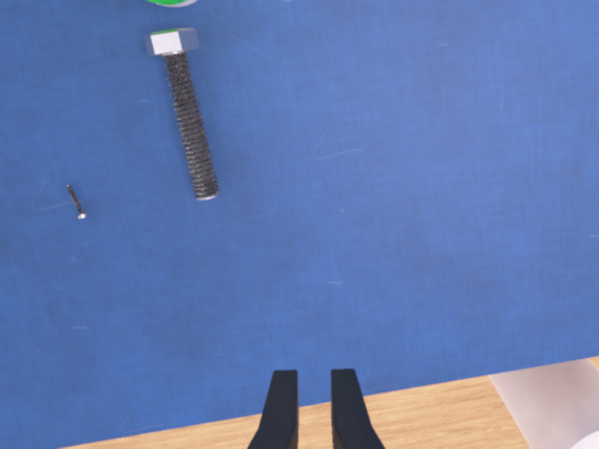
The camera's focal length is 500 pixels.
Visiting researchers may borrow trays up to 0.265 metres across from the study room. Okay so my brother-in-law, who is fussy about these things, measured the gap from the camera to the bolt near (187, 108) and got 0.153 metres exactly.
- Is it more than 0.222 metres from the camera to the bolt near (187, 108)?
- no
